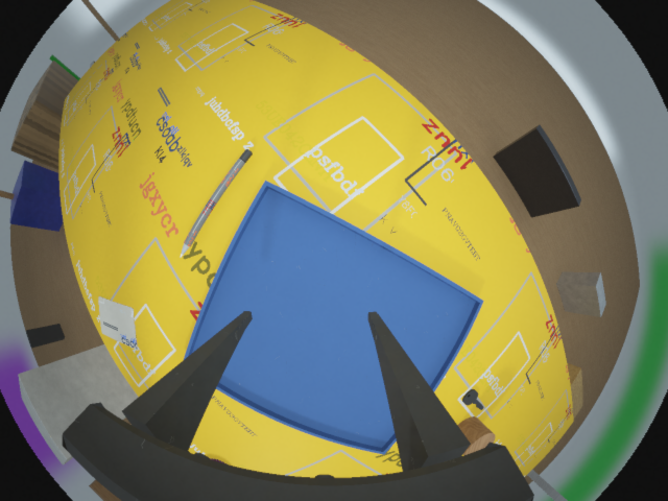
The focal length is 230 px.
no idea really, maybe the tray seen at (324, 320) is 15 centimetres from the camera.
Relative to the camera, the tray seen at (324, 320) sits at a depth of 19.3 centimetres.
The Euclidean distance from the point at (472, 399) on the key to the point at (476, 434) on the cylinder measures 4.8 centimetres.
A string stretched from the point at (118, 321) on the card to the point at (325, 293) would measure 27.3 centimetres.
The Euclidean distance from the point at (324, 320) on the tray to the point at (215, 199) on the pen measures 15.2 centimetres.
